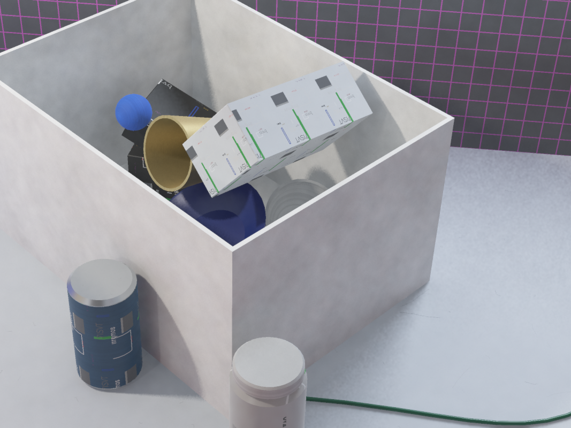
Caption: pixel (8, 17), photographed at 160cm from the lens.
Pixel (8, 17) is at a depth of 160cm.
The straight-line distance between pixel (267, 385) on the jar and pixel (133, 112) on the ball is 38cm.
